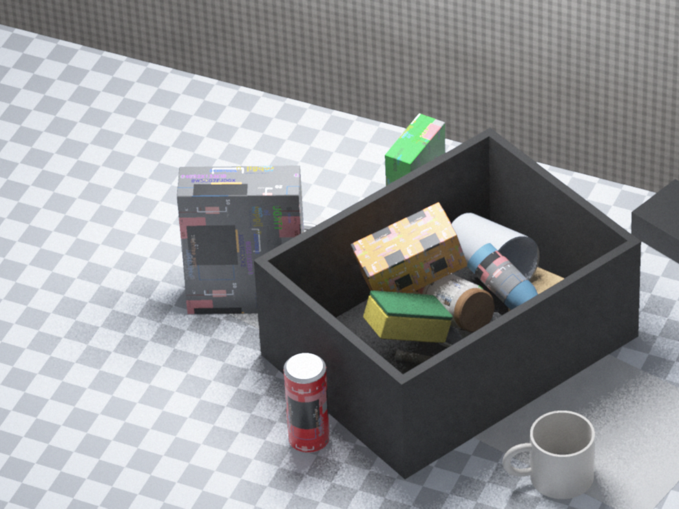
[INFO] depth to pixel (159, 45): 5.17 meters
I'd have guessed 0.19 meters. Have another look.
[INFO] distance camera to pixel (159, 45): 5.17 meters
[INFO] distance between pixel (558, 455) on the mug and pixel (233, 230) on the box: 0.54 meters
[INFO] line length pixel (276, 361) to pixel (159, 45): 0.86 meters
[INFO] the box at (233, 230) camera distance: 4.46 meters
